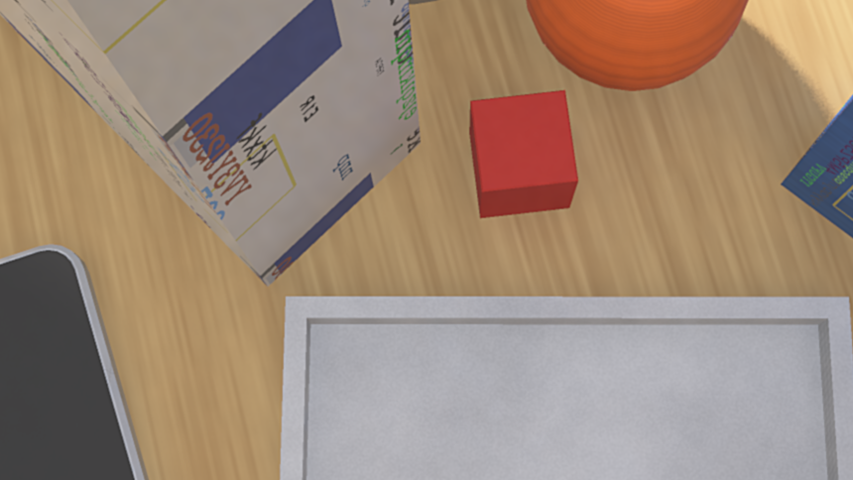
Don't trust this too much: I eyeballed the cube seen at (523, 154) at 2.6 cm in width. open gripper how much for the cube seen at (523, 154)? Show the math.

Distance ~ 30.8 cm
Endpoints: (472, 160), (573, 148)
Apparent size = sqrt((573 - 472)**2 + (160 - 148)**2) = 102 px
Focal length ~ 1170 px
Real size = distance * apparent size / focal length = 30.8 * 102 / 1170 = 2.7 cm
